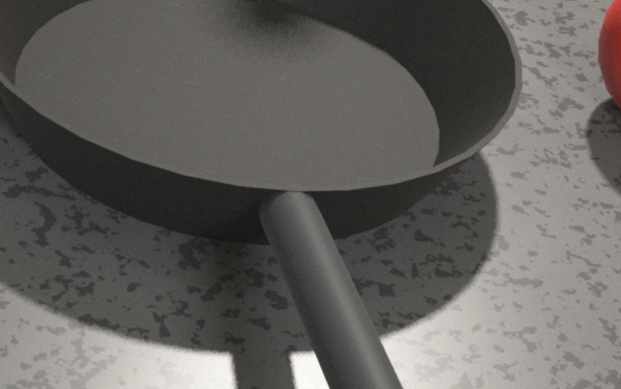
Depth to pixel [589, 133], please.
887 mm.

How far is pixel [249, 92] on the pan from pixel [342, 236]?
100 mm.

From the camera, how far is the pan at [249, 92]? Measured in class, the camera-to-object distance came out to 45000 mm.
I think there's been a mix-up: it looks like 855 mm, not 45000 mm.

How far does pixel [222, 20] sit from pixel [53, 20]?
79 mm.

